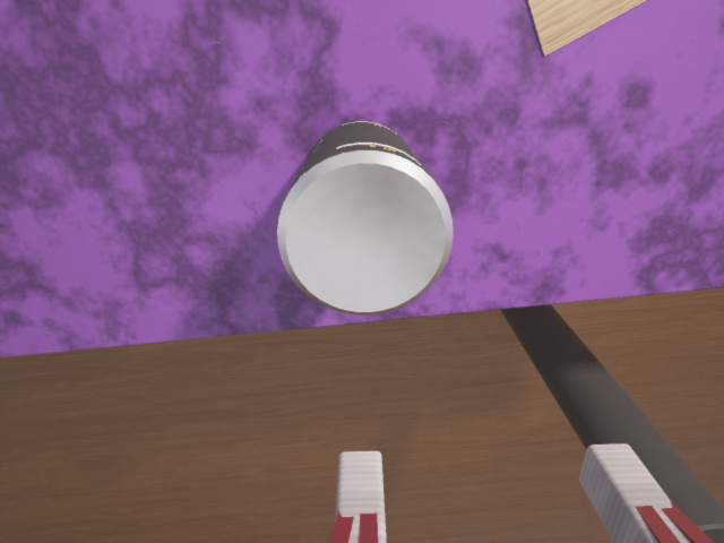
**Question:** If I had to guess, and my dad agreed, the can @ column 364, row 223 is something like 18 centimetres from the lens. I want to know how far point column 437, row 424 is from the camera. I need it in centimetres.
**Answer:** Its depth is about 156.3 cm.

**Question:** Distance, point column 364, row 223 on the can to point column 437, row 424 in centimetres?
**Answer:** They're about 154.9 cm apart.

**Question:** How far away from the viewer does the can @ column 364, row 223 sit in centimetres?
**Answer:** Roughly 16.6 cm.

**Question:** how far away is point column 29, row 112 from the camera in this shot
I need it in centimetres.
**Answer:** Roughly 24.7 cm.

